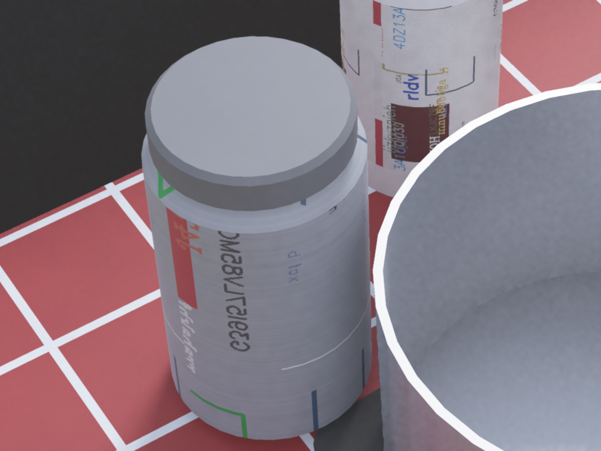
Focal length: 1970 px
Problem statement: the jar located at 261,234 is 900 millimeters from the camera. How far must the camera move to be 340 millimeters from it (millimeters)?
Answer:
560
